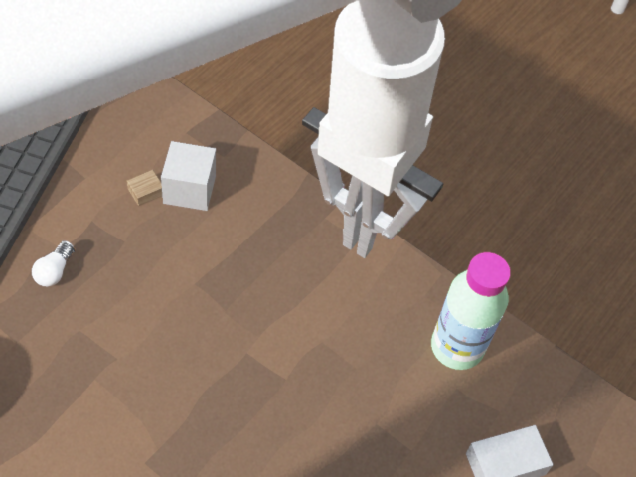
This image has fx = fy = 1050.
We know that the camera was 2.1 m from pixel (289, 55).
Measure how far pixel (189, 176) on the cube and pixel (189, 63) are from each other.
I get 0.52 m.
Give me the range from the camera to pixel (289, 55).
It's 2.1 m, as stated.
